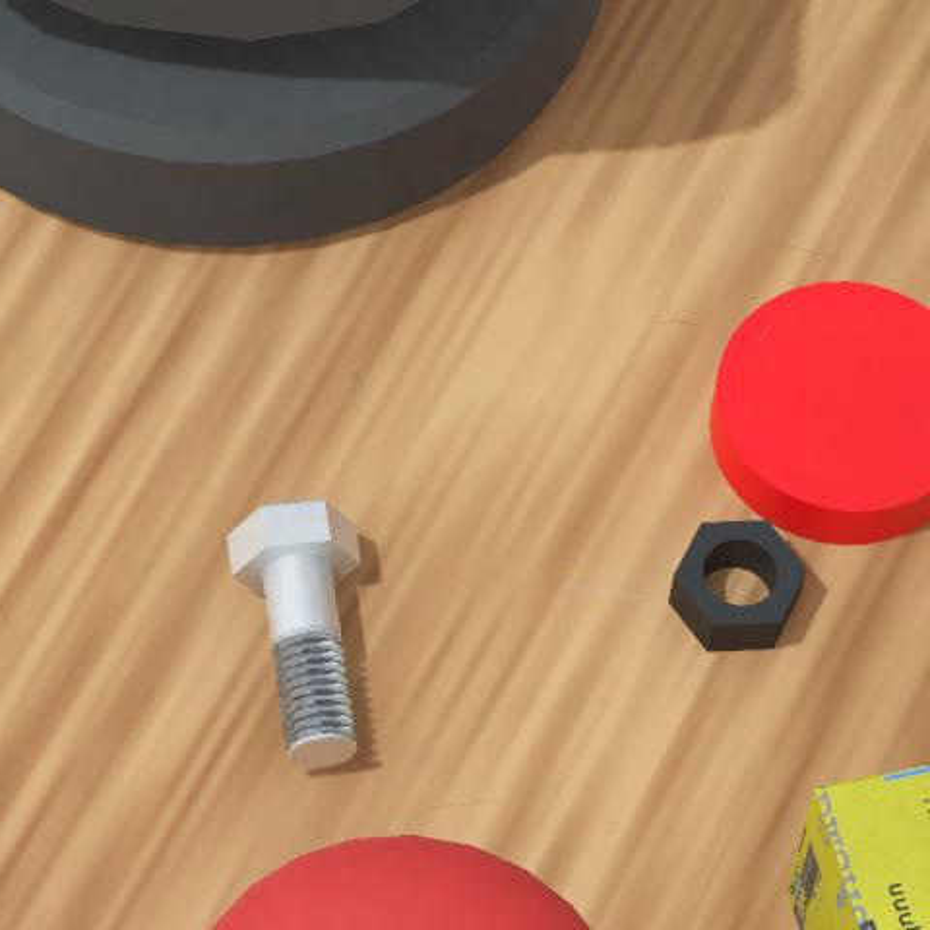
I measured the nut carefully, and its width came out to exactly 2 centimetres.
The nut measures 2 centimetres across.
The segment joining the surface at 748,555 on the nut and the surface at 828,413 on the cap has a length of 2.8 centimetres.
